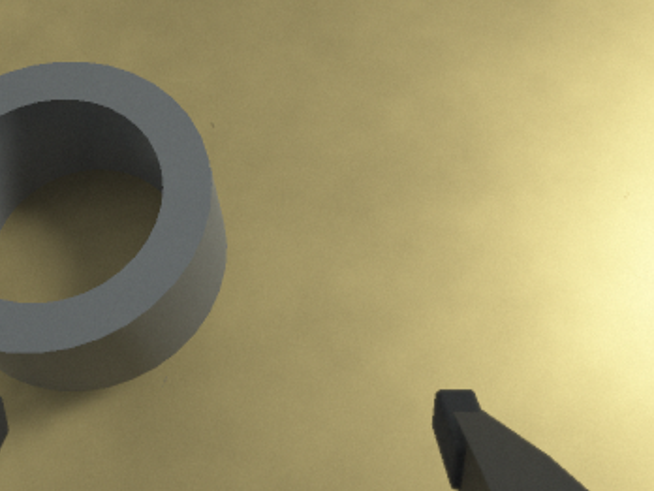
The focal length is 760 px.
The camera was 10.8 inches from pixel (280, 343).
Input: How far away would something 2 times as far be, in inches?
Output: 21.6 inches
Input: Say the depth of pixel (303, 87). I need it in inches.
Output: 12.7 inches
